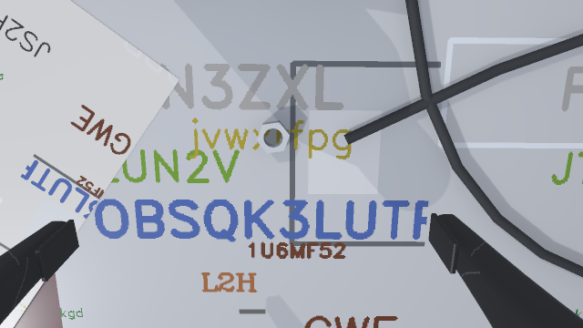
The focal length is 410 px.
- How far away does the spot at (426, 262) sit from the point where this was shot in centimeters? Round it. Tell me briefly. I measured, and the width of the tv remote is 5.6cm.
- Somewhere near 20cm.
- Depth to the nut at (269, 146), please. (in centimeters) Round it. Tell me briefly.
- Roughly 18cm from the viewpoint.
